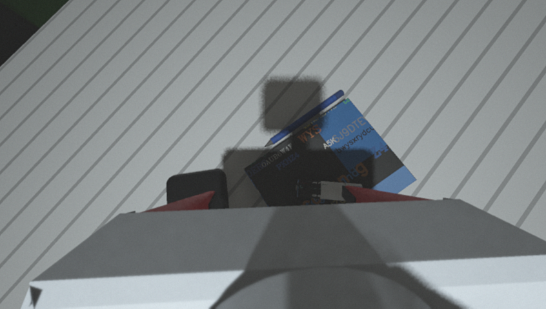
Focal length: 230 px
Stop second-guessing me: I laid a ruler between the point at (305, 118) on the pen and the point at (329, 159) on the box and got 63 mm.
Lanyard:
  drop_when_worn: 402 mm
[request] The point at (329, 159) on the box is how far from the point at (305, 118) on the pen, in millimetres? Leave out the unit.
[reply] 63
